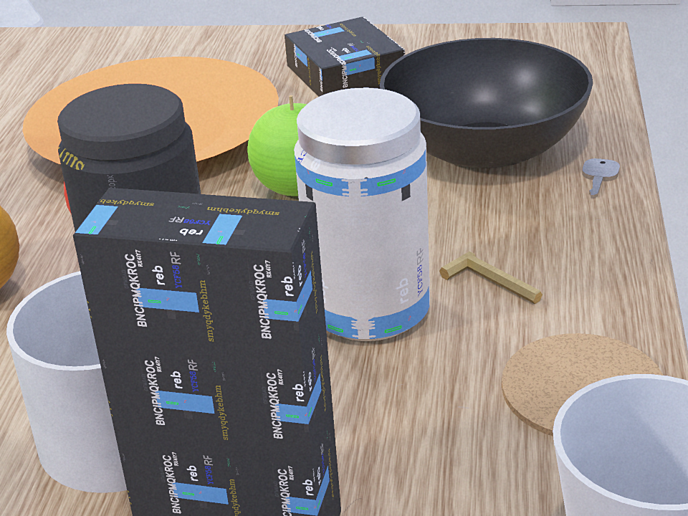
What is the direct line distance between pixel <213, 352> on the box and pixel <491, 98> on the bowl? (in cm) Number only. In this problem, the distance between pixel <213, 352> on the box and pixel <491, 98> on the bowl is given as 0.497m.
49.7
